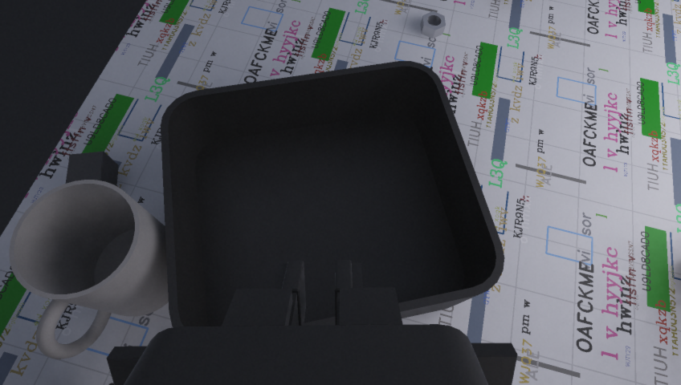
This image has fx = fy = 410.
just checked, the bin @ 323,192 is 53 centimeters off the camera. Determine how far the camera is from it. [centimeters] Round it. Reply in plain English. No need to estimate: it's 53 centimeters.
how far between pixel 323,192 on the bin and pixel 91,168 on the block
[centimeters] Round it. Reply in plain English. I get 28 centimeters.
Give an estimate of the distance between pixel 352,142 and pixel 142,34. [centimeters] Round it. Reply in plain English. Straight line: 37 centimeters.
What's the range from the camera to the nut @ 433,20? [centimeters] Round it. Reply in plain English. That's 65 centimeters.
